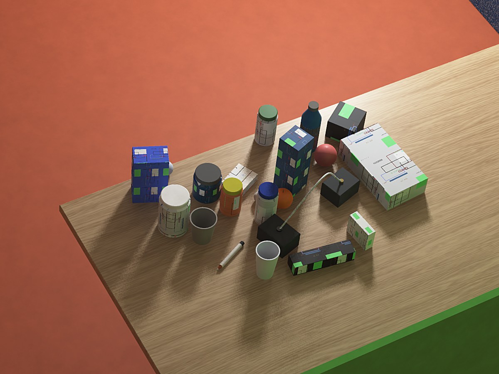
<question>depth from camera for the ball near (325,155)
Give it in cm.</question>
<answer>448 cm</answer>
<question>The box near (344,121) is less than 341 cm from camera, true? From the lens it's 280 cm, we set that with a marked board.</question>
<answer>Yes</answer>
